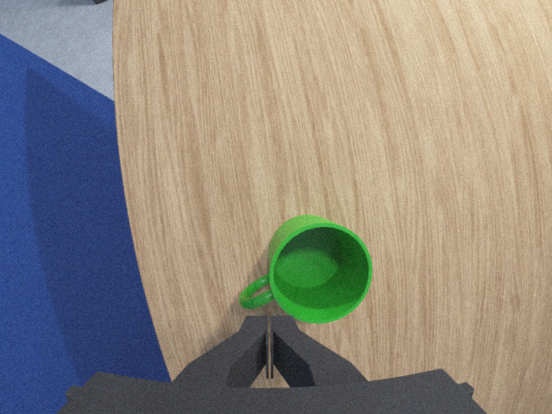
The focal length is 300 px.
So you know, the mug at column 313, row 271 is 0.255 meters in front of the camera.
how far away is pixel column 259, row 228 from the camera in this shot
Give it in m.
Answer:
0.255
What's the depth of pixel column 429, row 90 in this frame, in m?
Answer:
0.255
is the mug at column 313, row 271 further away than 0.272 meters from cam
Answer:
no
